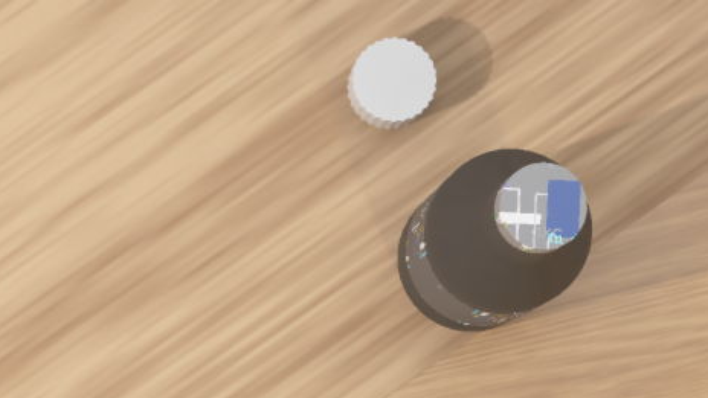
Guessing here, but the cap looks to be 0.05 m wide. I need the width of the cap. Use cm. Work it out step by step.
Depth ≈ 145.4 cm
Opposite edges: (356, 61), (426, 104)
Apparent span = √((426 − 356)² + (104 − 61)²) = 82 px
Focal length ≈ 3630 px
Physical span = depth × apparent span / focal length = 145.4 × 82 / 3630 = 3.3 cm
